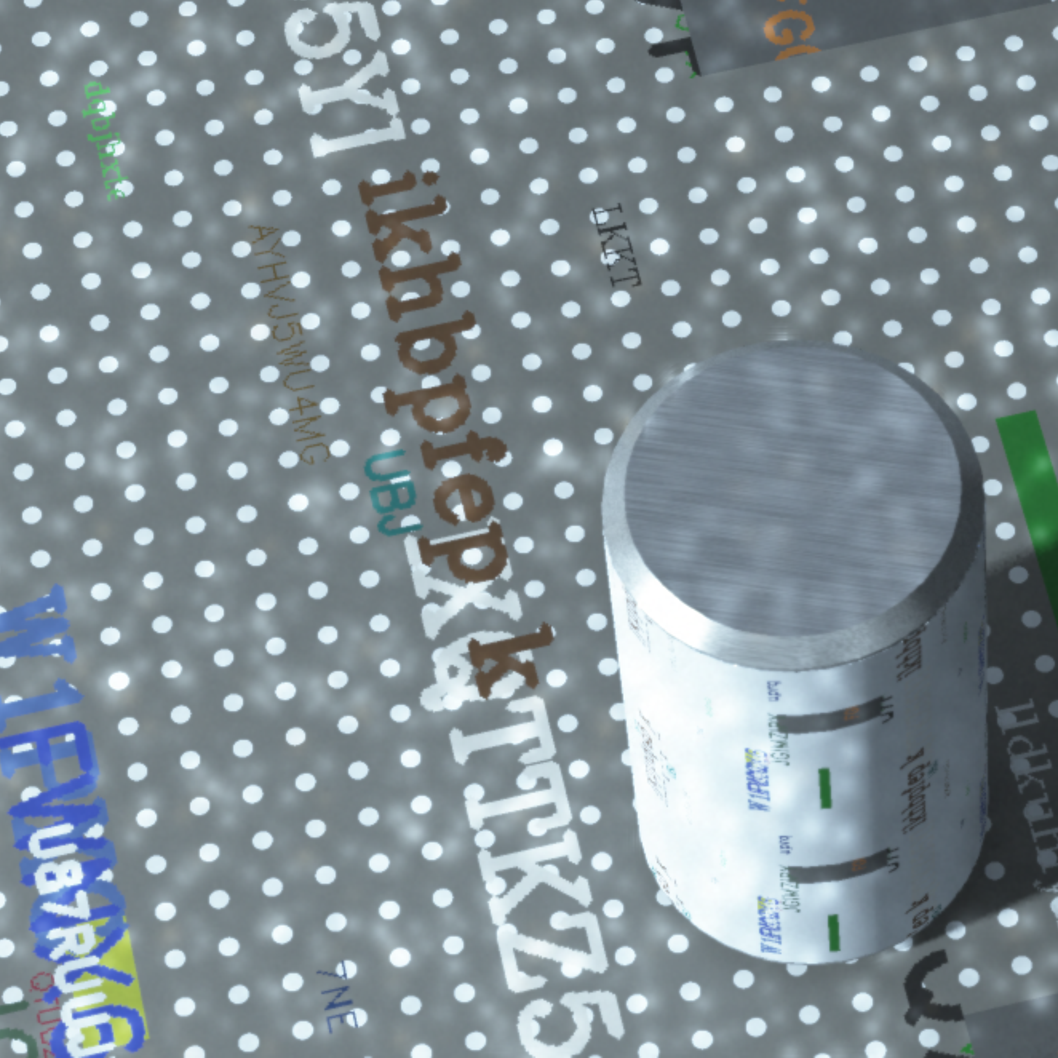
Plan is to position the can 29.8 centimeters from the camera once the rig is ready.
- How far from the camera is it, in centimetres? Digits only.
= 96.9
